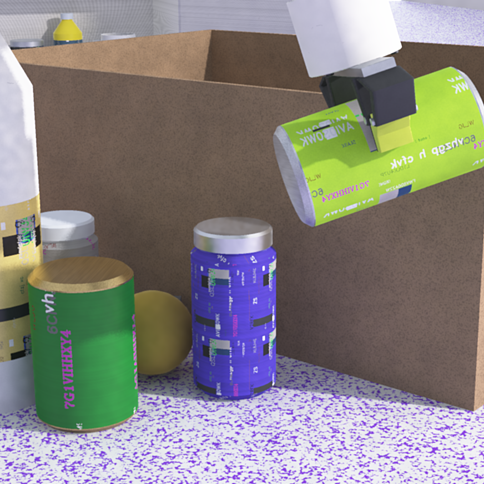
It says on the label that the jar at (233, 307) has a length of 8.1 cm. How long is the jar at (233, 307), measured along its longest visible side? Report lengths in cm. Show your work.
Real size ≈ 8.1 cm (your figure)
Answer: 8.1 cm
